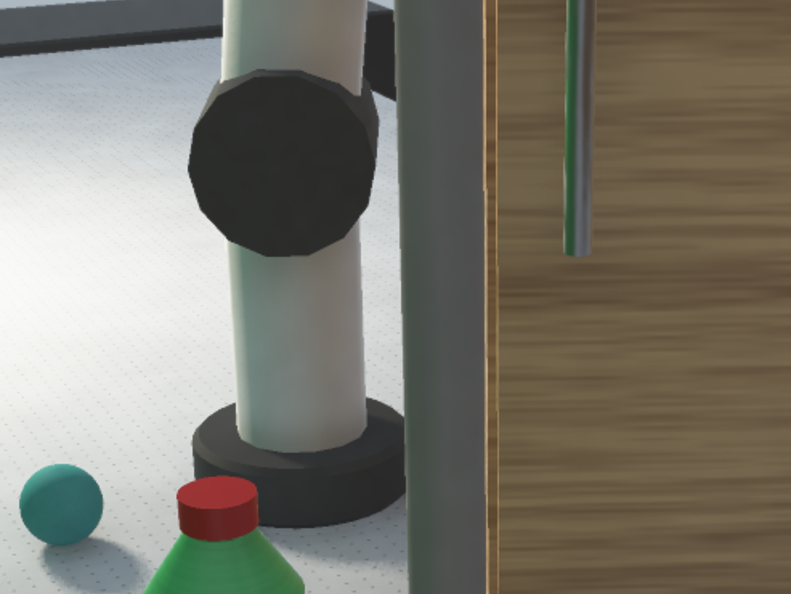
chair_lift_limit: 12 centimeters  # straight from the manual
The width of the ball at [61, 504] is 4 centimeters.
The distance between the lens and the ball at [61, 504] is 94 centimeters.
